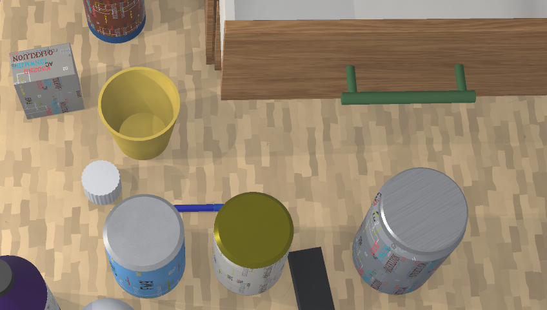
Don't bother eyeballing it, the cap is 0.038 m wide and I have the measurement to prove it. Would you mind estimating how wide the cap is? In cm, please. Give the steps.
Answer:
Real size ≈ 3.8 cm, as given
No estimate is needed, so the answer is 3.8 cm.
